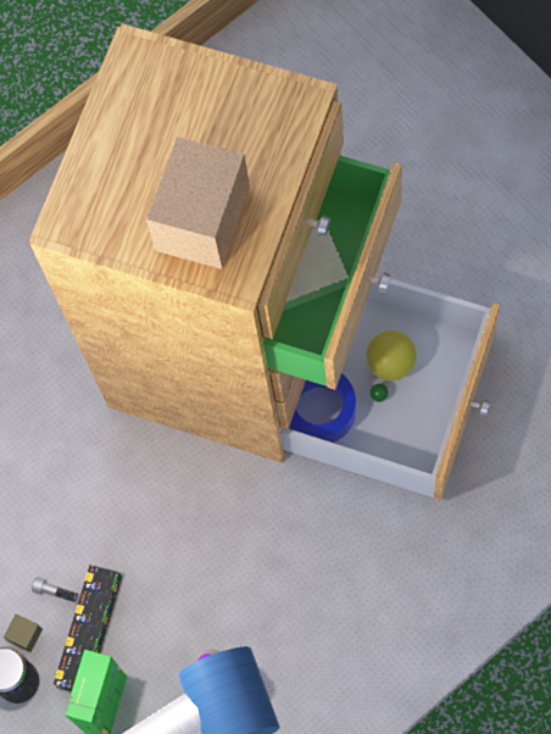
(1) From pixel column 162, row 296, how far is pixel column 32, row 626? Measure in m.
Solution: 0.72 m
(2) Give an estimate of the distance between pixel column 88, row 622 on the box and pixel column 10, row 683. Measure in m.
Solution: 0.17 m
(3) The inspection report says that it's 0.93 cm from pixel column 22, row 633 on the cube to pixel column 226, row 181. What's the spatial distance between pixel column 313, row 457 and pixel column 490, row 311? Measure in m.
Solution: 0.36 m
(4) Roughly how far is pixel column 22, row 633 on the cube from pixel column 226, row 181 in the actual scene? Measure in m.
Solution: That 0.93 cm doesn't fit this picture. I'd estimate 0.93 m.
